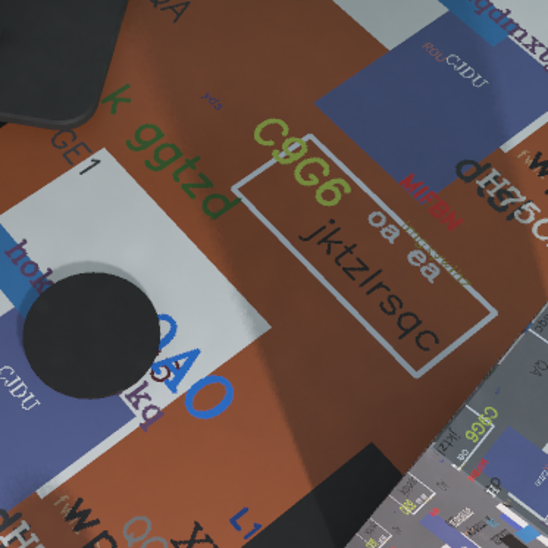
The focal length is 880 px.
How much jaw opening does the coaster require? about 8.7 centimeters
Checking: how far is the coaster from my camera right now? about 56.3 centimeters
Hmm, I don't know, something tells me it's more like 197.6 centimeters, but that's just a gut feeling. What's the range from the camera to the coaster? about 56.3 centimeters
